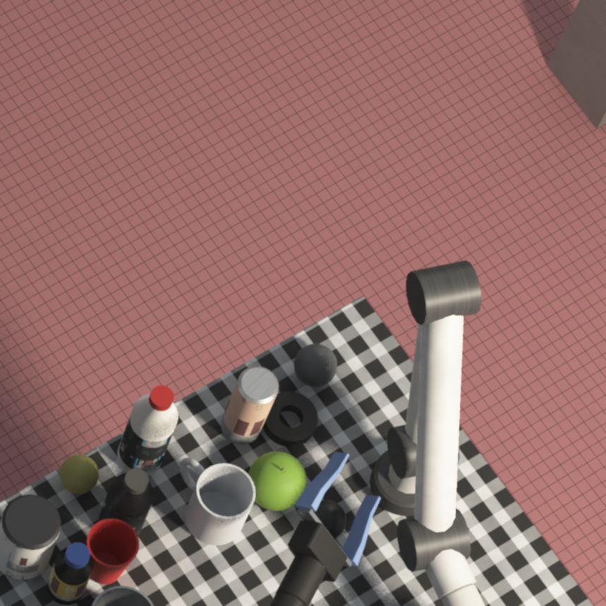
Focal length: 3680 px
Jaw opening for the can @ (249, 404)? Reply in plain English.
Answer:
About 0.05 m across.
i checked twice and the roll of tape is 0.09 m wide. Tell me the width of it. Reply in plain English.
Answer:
0.09 m wide.
